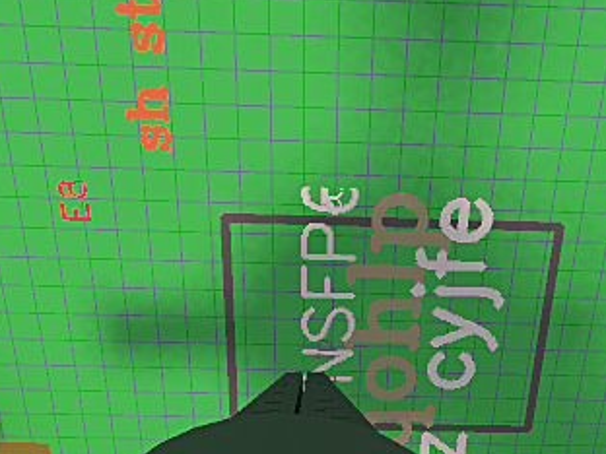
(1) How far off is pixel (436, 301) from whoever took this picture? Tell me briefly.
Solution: The depth is 6.1 inches.
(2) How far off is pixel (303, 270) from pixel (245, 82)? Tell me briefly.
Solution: 2 inches
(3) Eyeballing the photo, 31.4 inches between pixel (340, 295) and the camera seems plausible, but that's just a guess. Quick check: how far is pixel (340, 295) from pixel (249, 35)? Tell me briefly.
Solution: It comes to 2.8 inches.
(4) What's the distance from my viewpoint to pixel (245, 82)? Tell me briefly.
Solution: The camera is 5.7 inches from pixel (245, 82).
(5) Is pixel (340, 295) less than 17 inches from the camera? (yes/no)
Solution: Yes.
